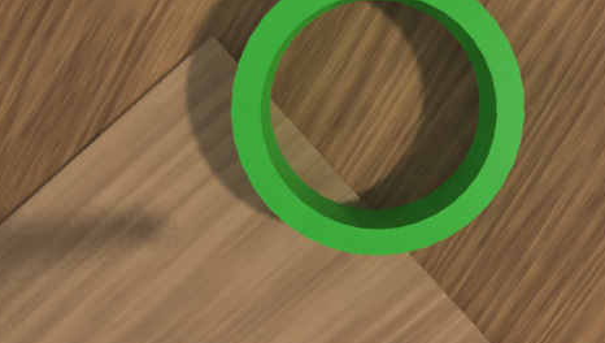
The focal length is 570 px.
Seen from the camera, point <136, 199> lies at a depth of 218 millimetres.
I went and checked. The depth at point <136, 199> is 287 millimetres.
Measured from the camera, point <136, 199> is 287 millimetres away.
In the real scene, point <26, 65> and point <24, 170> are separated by 49 millimetres, point to point.
